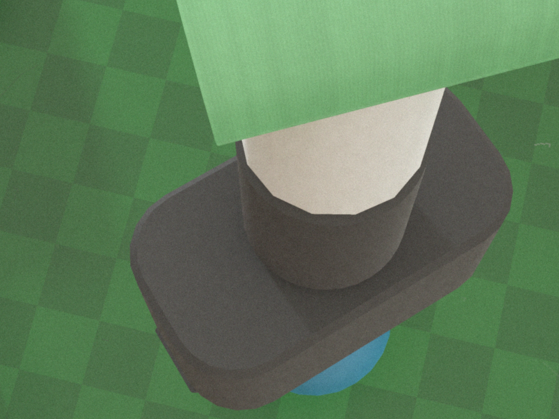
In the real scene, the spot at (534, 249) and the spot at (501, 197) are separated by 21.6 cm, point to point.
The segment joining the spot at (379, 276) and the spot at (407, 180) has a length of 5.5 cm.
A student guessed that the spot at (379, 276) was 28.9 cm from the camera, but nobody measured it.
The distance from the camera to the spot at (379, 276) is 26.9 cm.
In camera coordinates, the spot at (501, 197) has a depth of 27.7 cm.
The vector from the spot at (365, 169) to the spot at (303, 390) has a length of 18 cm.
